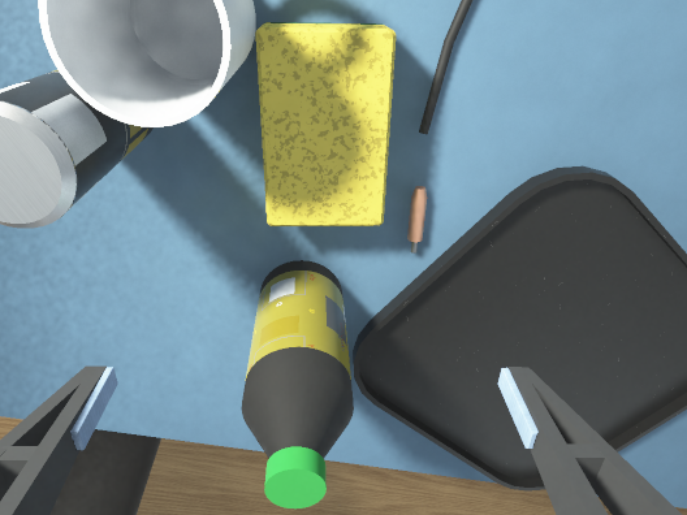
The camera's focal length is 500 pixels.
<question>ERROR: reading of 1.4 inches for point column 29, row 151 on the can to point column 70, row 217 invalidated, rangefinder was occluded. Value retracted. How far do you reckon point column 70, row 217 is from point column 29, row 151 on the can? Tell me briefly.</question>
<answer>Roughly 6.7 inches in a straight line.</answer>
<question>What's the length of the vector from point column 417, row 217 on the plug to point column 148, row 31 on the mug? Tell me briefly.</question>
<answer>Somewhere around 8 inches.</answer>
